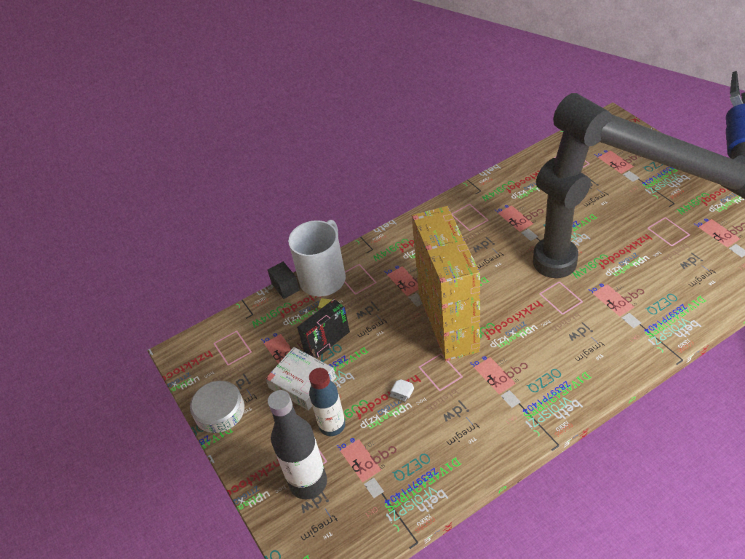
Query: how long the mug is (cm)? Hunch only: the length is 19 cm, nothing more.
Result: 14 cm
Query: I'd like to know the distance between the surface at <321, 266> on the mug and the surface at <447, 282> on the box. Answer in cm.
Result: 30 cm
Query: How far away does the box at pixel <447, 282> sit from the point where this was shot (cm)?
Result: 117 cm
